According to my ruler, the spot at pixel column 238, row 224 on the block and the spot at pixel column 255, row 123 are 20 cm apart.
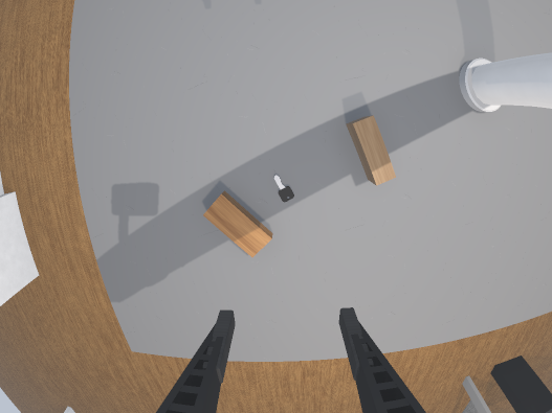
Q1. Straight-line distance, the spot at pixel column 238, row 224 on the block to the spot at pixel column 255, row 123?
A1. 20 cm.

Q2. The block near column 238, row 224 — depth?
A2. ~55 cm.

